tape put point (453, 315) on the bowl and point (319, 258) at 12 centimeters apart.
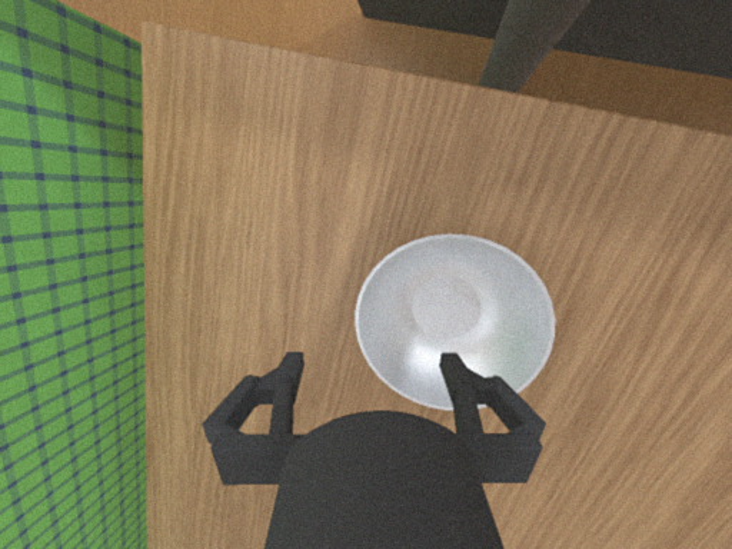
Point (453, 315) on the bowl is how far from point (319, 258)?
12 centimeters
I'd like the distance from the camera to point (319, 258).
roughly 24.6 centimeters
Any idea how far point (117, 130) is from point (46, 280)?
roughly 18.5 centimeters
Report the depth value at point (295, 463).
roughly 6.6 centimeters
